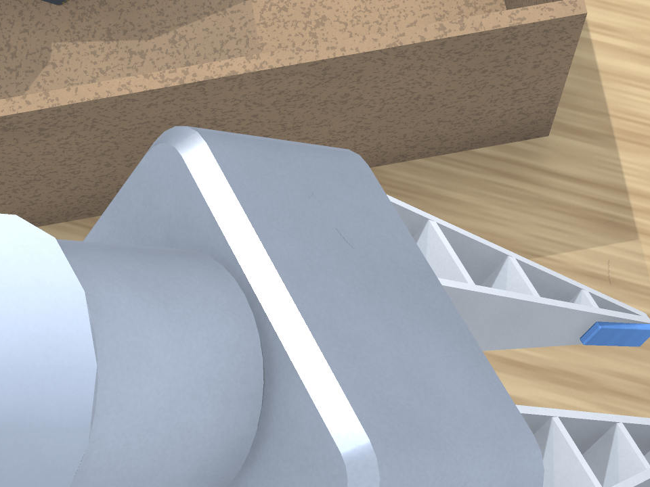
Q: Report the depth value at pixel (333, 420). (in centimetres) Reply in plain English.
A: Pixel (333, 420) is at a depth of 30.1 centimeters.
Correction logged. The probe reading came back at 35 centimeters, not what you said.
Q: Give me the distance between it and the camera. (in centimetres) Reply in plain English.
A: The z-distance from the camera to pixel (333, 420) is 35 centimeters.
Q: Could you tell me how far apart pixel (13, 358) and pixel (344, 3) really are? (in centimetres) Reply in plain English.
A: Between pixel (13, 358) and pixel (344, 3), the distance is 48.4 centimeters.
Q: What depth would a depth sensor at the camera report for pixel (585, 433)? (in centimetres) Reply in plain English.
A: The camera sees pixel (585, 433) at a depth of 45.7 centimeters.
